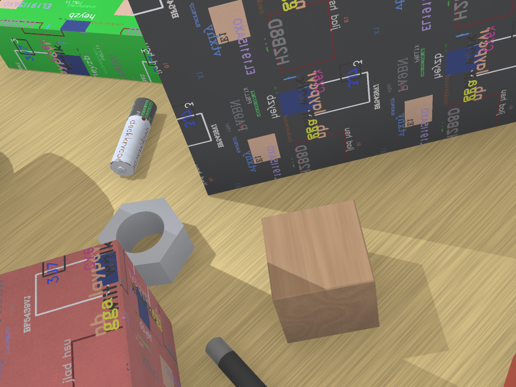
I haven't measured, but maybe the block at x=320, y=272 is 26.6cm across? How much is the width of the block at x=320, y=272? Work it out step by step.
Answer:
Distance from the camera ≈ 25.9 cm
Endpoints: (270, 282), (370, 262)
Apparent size = √((370 − 270)² + (282 − 262)²) = 102 px
Focal length ≈ 640 px
Real size = distance from the camera × apparent size ÷ focal length = 25.9 × 102 ÷ 640 = 4.1 cm
